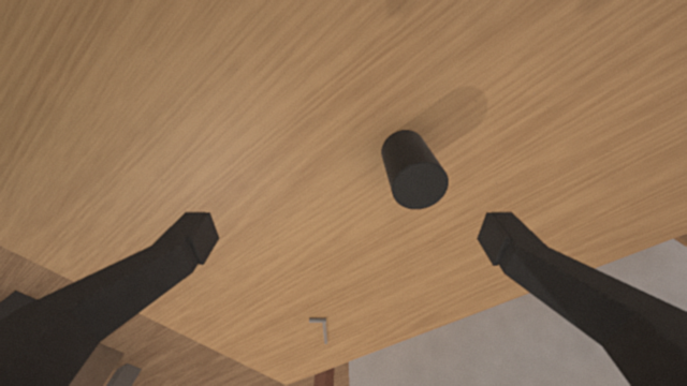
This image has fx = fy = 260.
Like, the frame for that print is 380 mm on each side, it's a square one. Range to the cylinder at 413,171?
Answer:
~178 mm
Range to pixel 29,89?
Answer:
~215 mm
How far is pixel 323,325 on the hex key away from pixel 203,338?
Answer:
~205 mm
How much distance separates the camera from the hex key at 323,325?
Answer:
~390 mm
